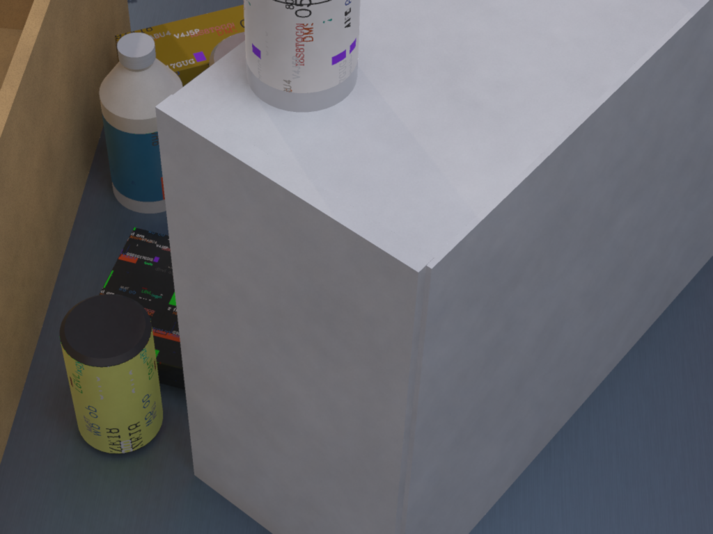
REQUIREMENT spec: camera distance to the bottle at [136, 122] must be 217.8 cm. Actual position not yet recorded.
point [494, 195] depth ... 80.8 cm.
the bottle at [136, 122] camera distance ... 122.7 cm.
